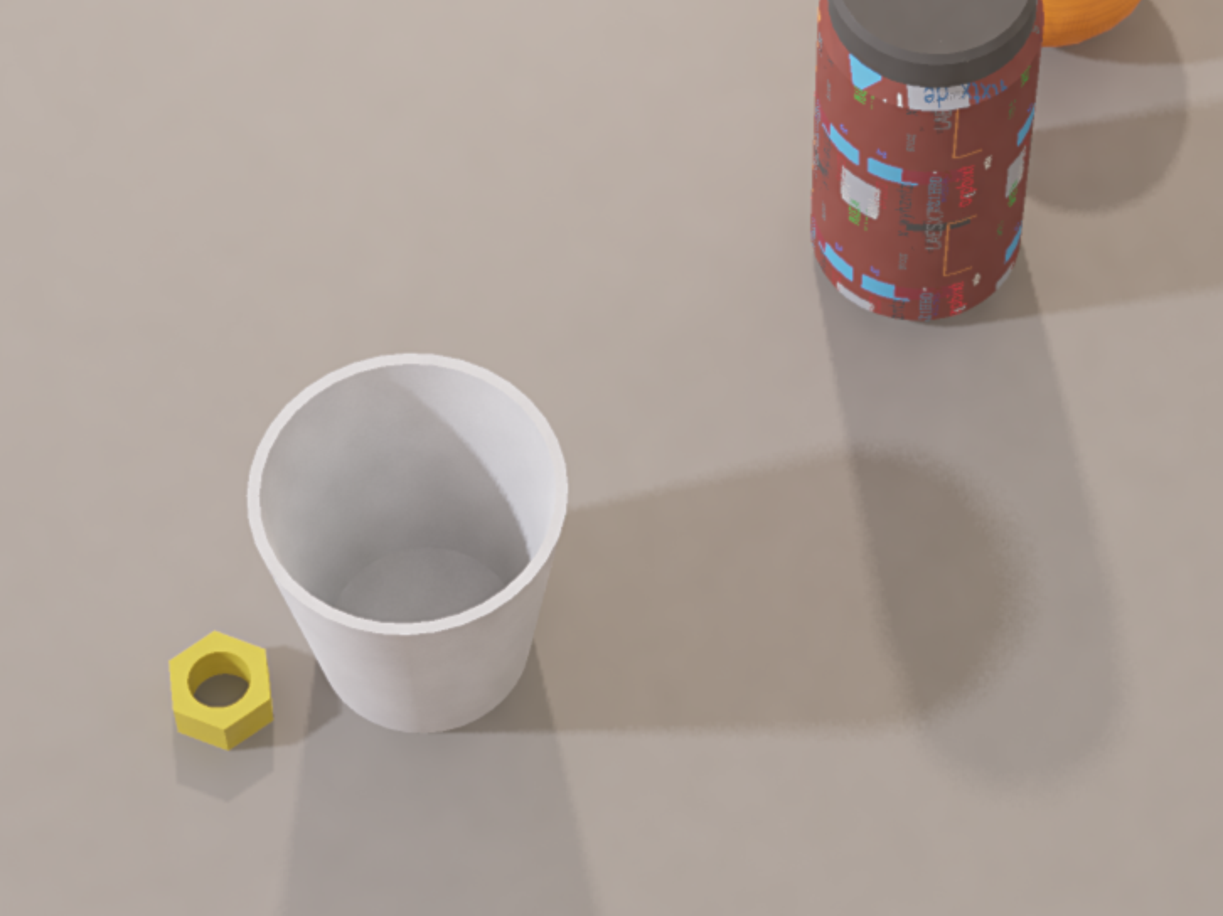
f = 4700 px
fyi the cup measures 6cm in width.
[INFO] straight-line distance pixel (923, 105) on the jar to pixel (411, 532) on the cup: 14cm
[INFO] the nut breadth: 2cm
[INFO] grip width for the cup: 6cm
